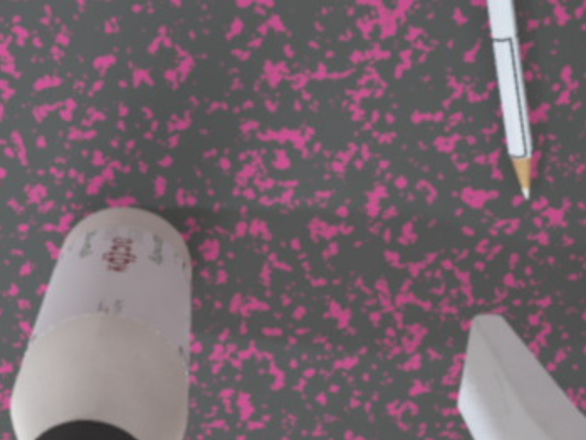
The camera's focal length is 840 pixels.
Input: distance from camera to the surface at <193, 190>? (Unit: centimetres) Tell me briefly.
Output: 27.2 cm or so.
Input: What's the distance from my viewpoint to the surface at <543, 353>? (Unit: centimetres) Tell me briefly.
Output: Estimated at 31.1 cm.
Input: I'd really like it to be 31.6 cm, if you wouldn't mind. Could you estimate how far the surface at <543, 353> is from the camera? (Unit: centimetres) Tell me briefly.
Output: Close to 31.1 cm.
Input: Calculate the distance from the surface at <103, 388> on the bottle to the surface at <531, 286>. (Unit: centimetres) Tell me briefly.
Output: I'd say 16.4 cm.
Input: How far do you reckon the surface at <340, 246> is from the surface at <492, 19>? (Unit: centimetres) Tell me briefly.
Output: Around 8.7 cm.
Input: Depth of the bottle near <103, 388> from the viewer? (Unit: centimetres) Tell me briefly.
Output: Its depth is about 19.2 cm.
